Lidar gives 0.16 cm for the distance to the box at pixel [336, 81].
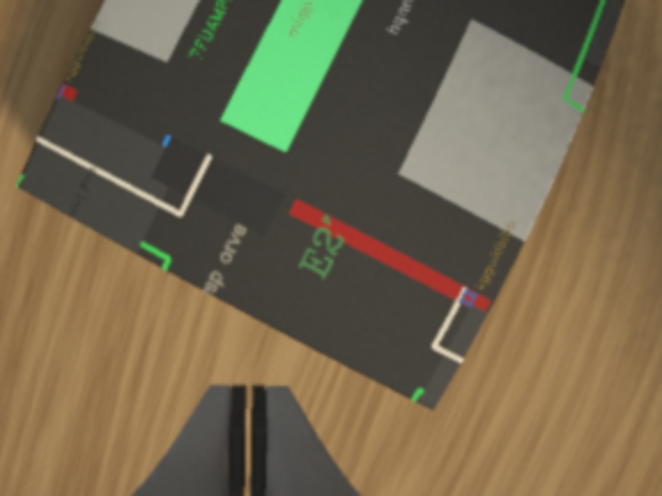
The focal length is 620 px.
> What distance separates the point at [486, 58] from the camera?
0.16 m
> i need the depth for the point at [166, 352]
0.2 m
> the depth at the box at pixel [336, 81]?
That 0.16 cm doesn't fit this picture. I'd estimate 0.16 m.
